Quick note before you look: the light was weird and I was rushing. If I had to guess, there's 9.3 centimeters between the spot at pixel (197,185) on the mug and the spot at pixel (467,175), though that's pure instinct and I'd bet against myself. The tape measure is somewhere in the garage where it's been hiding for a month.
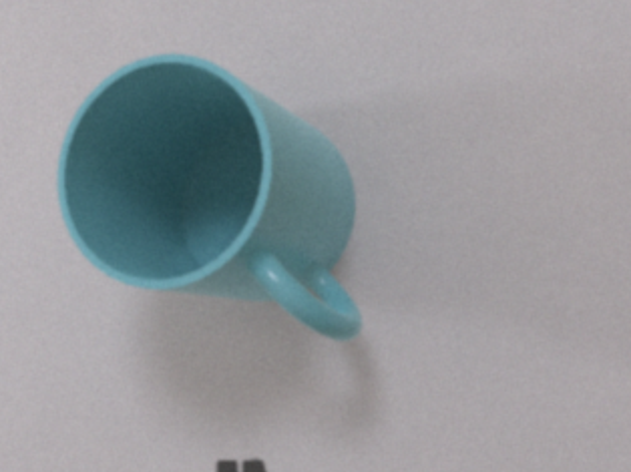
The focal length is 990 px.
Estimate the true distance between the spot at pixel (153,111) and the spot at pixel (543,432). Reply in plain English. The spot at pixel (153,111) and the spot at pixel (543,432) are 19.2 centimeters apart.
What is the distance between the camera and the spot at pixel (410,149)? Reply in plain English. Along the camera's viewing axis, the spot at pixel (410,149) is 42.5 centimeters out.
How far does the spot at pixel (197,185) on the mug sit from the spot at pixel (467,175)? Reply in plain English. A string stretched from the spot at pixel (197,185) on the mug to the spot at pixel (467,175) would measure 11.8 centimeters.
